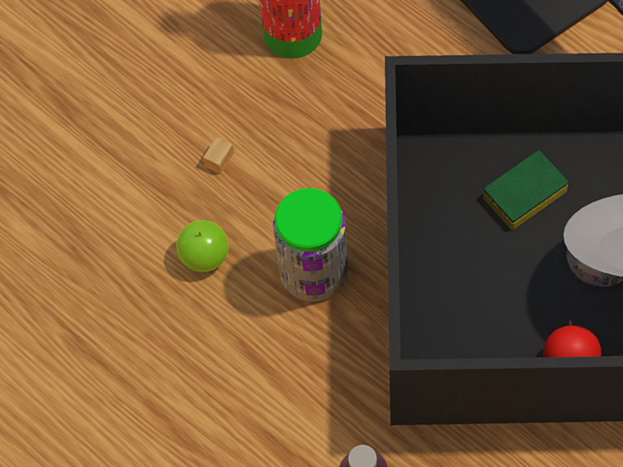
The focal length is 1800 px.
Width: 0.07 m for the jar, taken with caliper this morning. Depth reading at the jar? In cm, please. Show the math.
Actual size = 7.0 cm (from the question)
Edges: (276, 247), (345, 242)
Size in the image = √((345 − 276)² + (247 − 242)²) = 69 px
Distance = focal length × actual size ÷ size in the image = 1800 × 7.0 ÷ 69 = 182.6 cm
